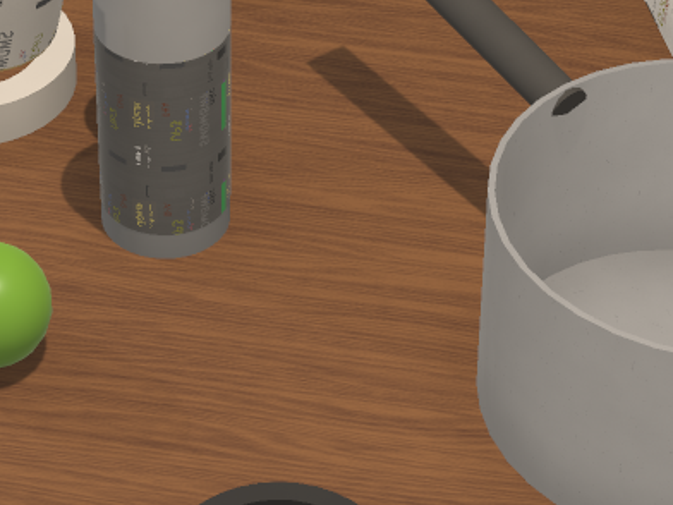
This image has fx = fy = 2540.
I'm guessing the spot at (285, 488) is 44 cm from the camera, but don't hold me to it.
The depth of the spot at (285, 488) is 104 cm.
